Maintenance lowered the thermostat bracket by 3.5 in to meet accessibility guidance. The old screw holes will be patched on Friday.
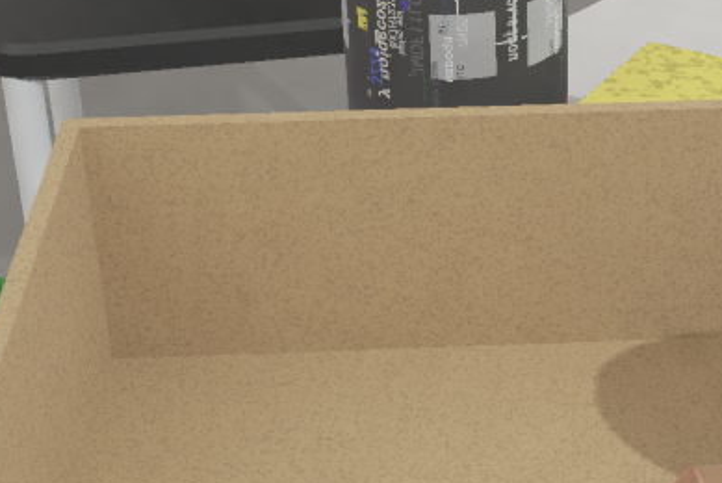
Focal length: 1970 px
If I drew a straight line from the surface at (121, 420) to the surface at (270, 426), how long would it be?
1.6 in

